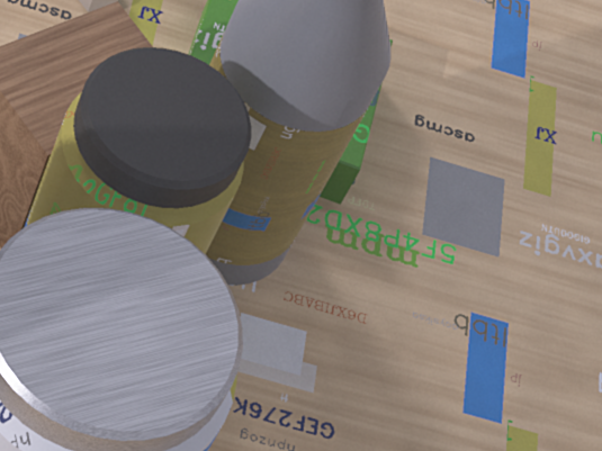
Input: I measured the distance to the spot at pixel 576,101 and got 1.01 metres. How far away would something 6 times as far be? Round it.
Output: 6.06 metres
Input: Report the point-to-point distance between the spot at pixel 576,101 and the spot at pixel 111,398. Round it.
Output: 0.44 metres
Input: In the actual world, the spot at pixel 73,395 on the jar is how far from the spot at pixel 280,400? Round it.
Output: 0.23 metres
